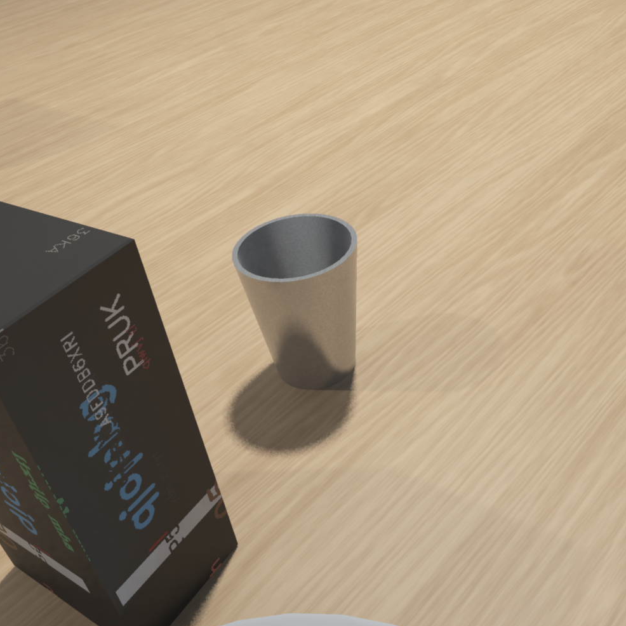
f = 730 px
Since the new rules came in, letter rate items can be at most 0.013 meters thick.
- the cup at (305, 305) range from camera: 0.382 meters
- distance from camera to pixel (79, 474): 0.254 meters
